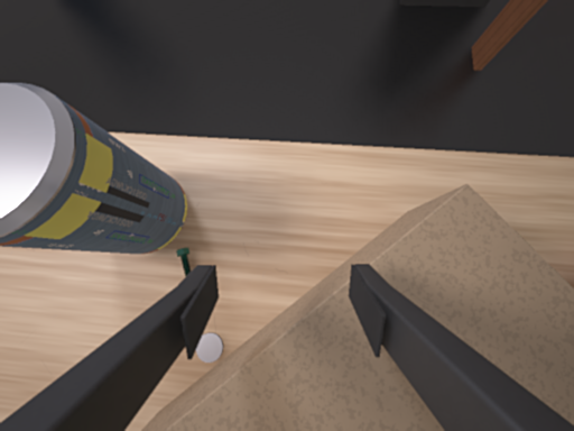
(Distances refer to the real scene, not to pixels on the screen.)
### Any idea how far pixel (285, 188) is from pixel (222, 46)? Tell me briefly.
Straight-line distance, pixel (285, 188) to pixel (222, 46): 151 cm.

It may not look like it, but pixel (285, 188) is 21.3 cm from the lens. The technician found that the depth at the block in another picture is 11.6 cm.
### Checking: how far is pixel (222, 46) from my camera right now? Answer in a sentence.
The depth of pixel (222, 46) is 139.5 cm.

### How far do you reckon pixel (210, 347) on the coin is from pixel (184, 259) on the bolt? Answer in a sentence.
Taking depth into account, pixel (210, 347) on the coin and pixel (184, 259) on the bolt are 7.5 cm apart.

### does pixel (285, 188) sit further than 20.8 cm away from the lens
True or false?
true

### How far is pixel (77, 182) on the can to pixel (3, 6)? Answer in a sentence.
The vector from pixel (77, 182) on the can to pixel (3, 6) has a length of 274.2 cm.

